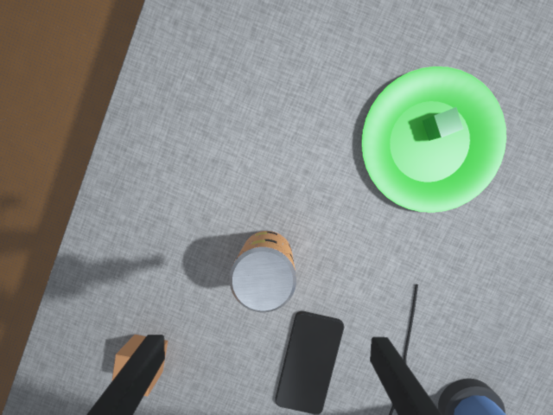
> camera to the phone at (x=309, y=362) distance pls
Around 16.3in.
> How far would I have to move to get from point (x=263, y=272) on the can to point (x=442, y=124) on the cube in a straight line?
Around 11.6in.
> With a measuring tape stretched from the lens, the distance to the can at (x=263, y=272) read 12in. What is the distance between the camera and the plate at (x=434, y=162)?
Around 15.7in.
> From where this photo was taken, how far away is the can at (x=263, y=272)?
12in.
